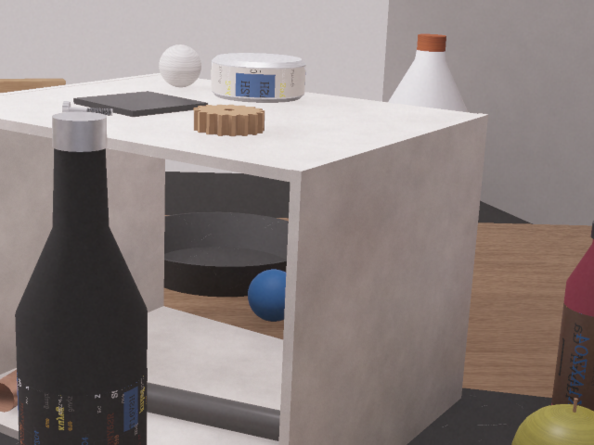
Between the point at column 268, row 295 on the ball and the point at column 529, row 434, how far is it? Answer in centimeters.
39.6cm

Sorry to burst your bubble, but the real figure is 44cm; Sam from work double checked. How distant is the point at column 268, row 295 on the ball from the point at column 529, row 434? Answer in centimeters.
44cm

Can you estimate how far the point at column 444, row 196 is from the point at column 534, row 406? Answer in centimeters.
26.6cm

